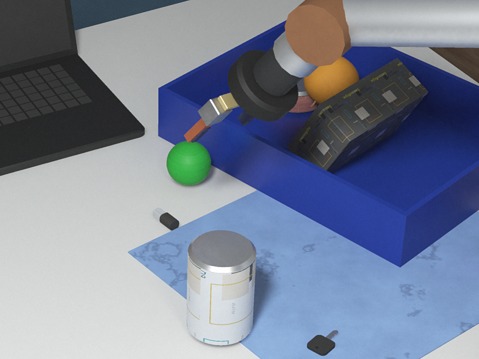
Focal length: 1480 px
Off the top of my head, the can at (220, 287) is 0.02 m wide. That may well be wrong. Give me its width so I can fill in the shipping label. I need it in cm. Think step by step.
Distance from the camera ≈ 160.8 cm
Opposite edges: (187, 287), (254, 288)
Size in pixels = √((254 − 187)² + (288 − 287)²) = 67 px
Real size = distance from the camera × size in pixels ÷ focal length = 160.8 × 67 ÷ 1480 = 7.3 cm
